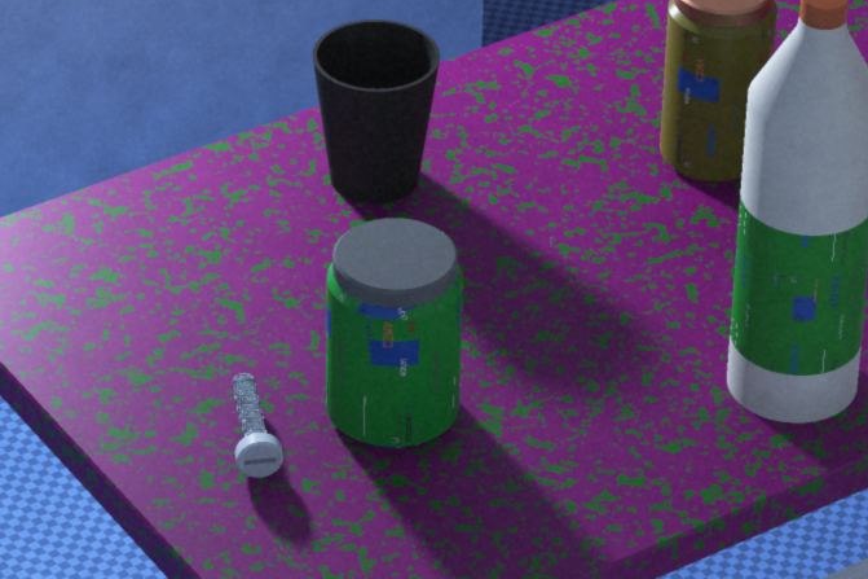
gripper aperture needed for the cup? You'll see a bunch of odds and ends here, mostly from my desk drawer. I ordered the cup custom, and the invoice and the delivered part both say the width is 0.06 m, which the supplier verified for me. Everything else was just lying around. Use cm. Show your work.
Real span ≈ 6.0 cm (as stated)
So the width is 6.0 cm.
